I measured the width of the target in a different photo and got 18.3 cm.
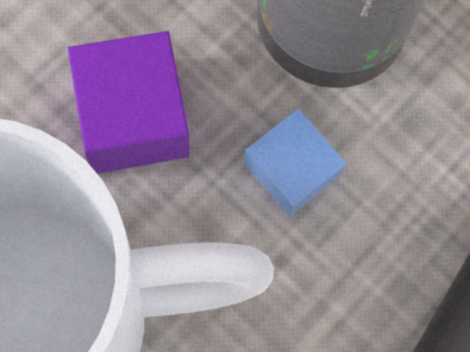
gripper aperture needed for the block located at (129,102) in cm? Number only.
3.1
